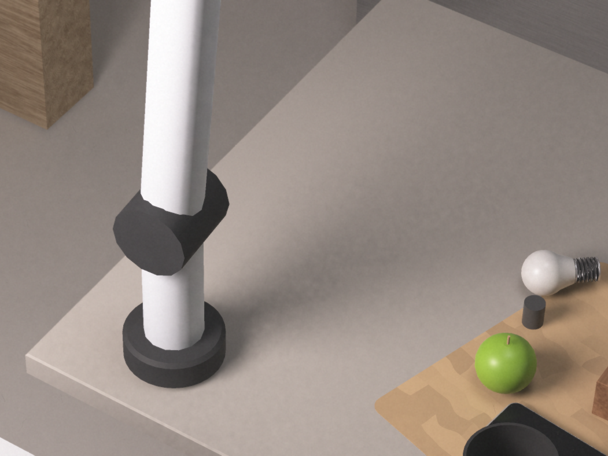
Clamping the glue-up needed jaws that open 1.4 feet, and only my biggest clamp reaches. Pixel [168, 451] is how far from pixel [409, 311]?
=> I'd say 3.2 feet.
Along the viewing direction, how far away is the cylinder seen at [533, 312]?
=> The cylinder seen at [533, 312] sits about 7.8 feet away.
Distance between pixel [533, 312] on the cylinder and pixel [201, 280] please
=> They're about 1.1 feet apart.
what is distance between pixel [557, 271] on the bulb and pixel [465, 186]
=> Estimated: 0.6 feet.
